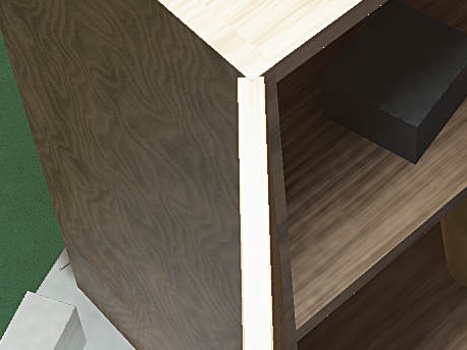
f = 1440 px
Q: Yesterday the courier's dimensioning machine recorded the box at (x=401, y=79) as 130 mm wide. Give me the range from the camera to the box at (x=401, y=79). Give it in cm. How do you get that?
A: Real size ≈ 13.0 cm, as given
Endpoints: (346, 48), (457, 107)
Size in the image = √((457 − 346)² + (107 − 48)²) = 126 px
Depth = focal length × real size / size in the image = 1440 × 13.0 / 126 = 148.6 cm
